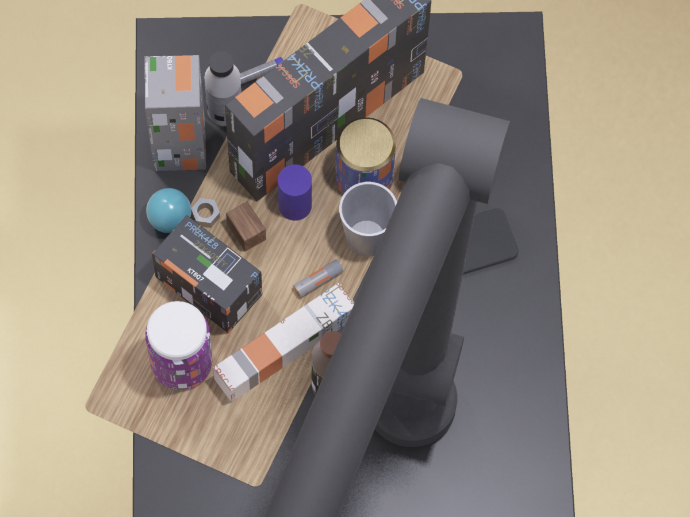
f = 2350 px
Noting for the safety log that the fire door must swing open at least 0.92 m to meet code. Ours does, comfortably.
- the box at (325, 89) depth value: 2.86 m
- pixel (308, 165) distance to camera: 3.02 m
